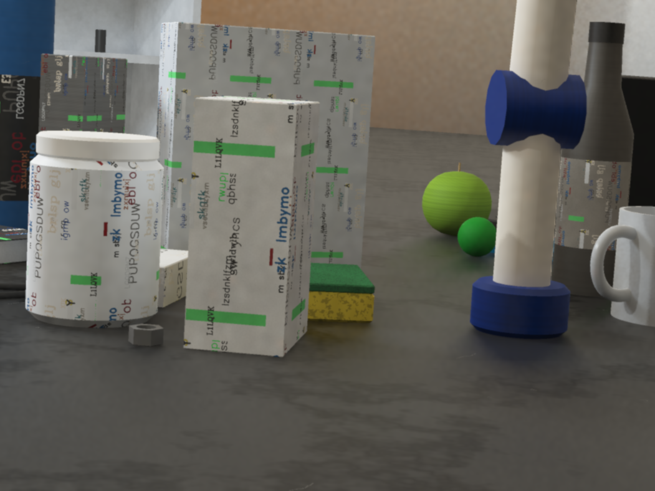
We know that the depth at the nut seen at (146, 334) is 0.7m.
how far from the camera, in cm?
70 centimetres
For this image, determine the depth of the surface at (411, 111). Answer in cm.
372.9 centimetres
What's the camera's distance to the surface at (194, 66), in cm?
89.6 centimetres
